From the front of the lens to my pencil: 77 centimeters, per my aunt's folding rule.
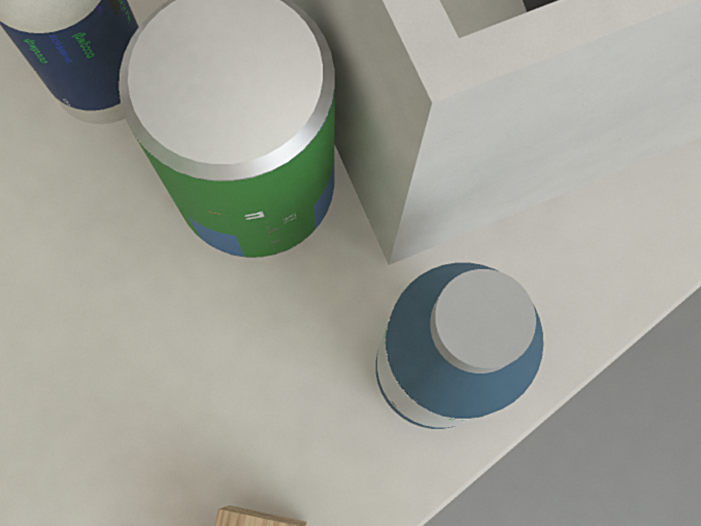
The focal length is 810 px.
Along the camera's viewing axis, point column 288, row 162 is 27.2 centimeters out.
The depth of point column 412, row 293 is 27.6 centimeters.
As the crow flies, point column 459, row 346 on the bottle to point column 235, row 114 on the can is 10.6 centimeters.
